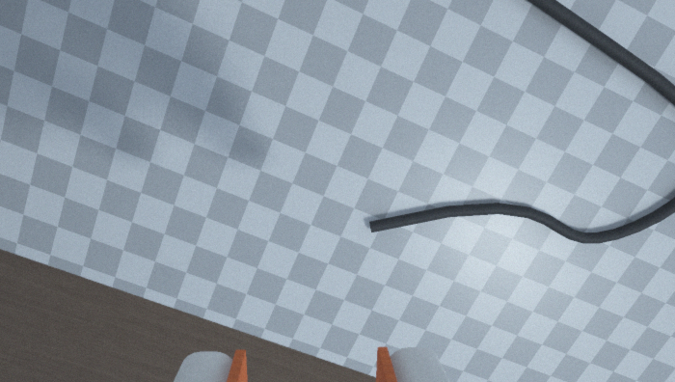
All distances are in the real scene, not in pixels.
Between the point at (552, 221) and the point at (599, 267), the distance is 4.2 cm.
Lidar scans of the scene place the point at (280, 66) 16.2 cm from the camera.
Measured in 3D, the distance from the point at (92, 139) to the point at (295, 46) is 9.8 cm.
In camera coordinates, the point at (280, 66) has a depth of 16.2 cm.
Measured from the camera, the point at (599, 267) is 19.6 cm away.
